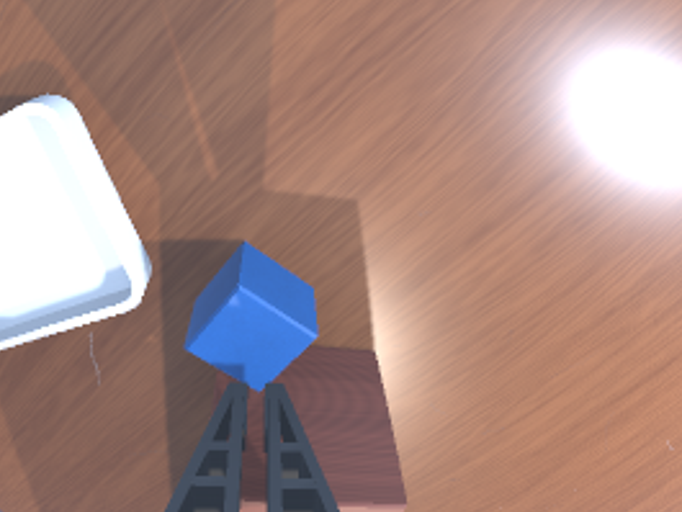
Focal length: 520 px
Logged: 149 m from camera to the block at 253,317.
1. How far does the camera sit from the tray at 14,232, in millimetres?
154mm
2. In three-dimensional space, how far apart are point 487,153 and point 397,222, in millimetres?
38mm
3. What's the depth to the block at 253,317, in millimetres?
I think there's been a mix-up: it looks like 149mm, not 149 m.
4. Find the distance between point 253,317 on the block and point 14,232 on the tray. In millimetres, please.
92mm
